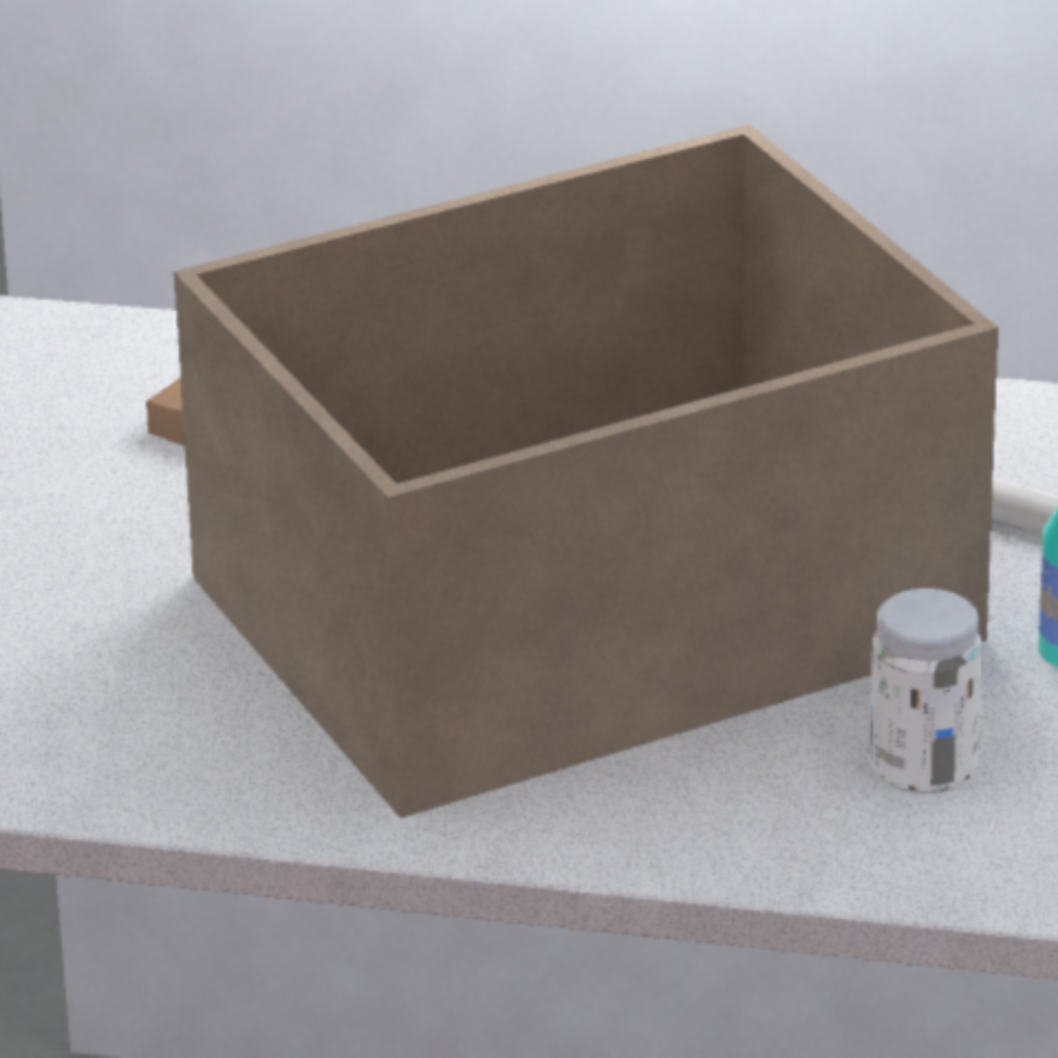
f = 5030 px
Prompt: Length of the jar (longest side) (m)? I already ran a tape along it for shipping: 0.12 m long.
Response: 0.12 m

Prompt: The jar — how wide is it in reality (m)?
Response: 0.06 m

